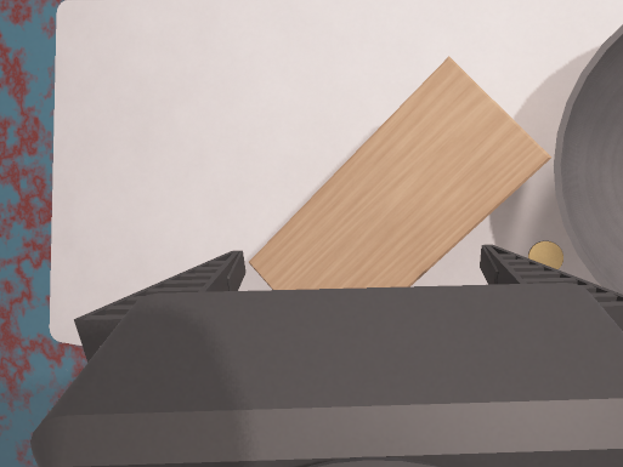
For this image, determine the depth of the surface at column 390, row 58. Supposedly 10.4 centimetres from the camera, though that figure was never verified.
26.4 centimetres

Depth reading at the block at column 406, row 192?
19.4 centimetres

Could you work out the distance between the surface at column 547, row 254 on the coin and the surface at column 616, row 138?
7 centimetres

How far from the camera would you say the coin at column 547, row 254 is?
24.1 centimetres

